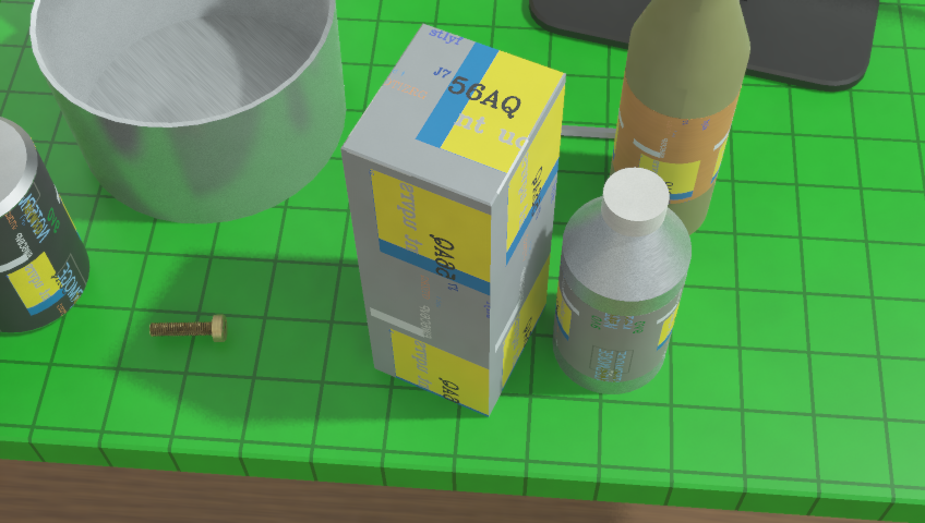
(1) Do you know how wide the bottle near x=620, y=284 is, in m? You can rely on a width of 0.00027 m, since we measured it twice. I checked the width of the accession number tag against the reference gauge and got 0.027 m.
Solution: About 0.06 m, going by the photo. Is 0.00027 m a typo?
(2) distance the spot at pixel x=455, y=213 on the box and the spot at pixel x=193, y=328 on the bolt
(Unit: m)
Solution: I get 0.232 m.
